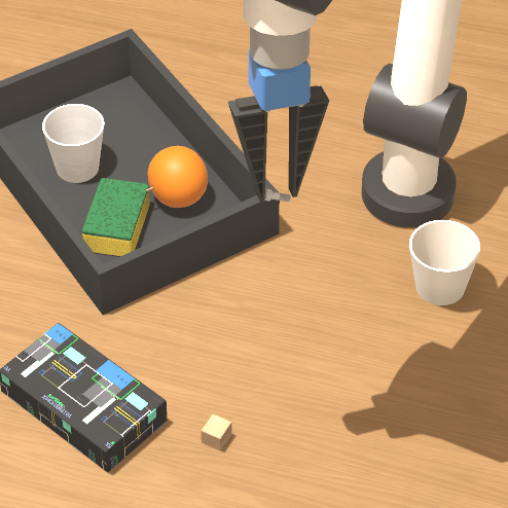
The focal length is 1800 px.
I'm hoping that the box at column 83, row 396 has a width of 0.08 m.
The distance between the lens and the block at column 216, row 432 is 2.08 m.
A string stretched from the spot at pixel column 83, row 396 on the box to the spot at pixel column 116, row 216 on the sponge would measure 0.29 m.
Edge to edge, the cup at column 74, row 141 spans 0.07 m.
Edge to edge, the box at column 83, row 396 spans 0.11 m.
